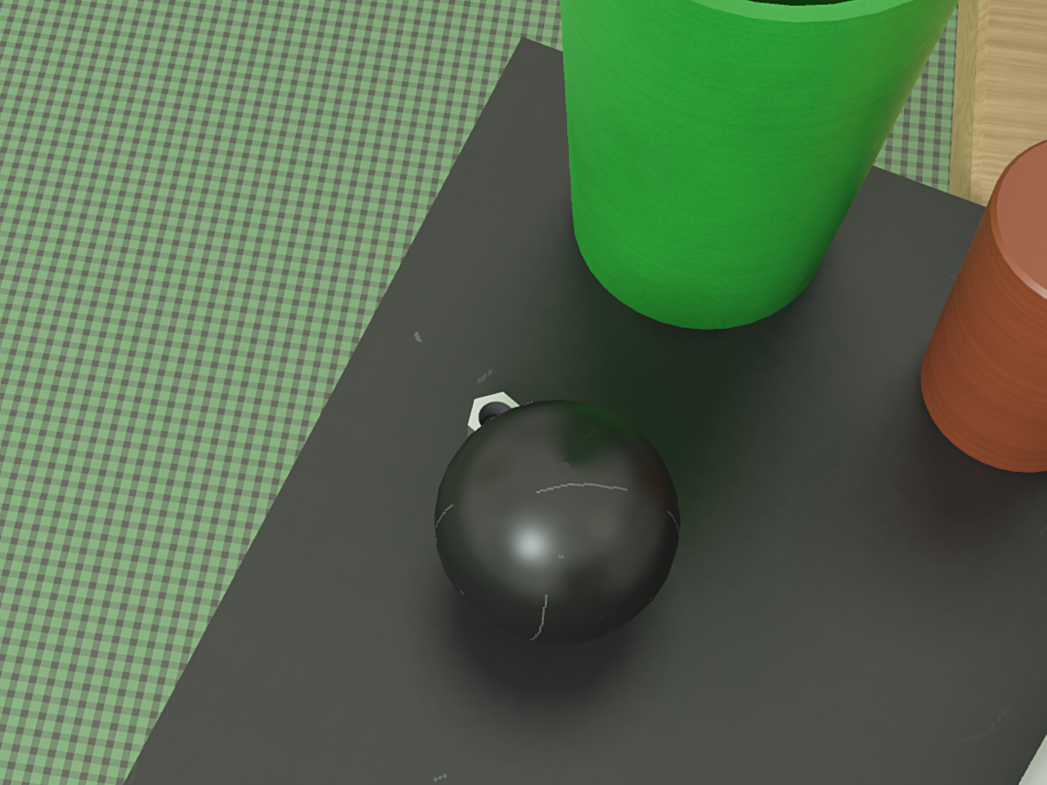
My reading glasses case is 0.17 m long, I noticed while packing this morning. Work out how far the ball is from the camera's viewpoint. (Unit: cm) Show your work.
Physical span ≈ 4.2 cm
Endpoints: (436, 506), (678, 538)
Apparent span = √((678 - 436)² + (538 - 506)²) = 244 px
Focal length ≈ 2240 px
Depth = focal length · physical span / apparent span = 2240 · 4.2 / 244 = 38.6 cm
